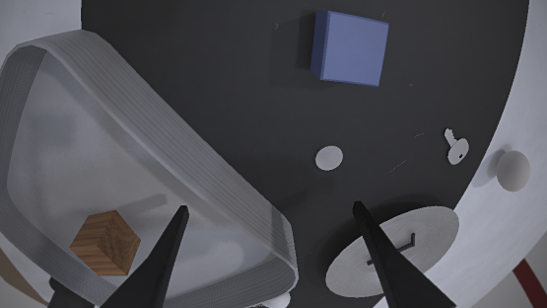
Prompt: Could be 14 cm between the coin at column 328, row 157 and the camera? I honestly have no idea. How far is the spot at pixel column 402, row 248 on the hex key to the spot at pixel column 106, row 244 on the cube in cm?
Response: Around 26.7cm.

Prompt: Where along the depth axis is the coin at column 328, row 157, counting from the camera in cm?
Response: Around 15.5cm.

